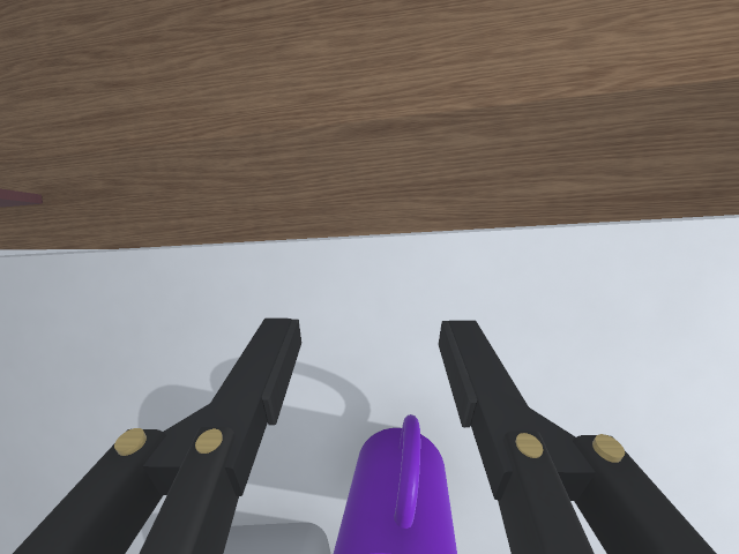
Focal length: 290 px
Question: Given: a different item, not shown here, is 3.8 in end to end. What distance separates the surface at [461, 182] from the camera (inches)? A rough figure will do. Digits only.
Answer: 40

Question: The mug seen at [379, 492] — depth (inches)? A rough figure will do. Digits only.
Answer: 7

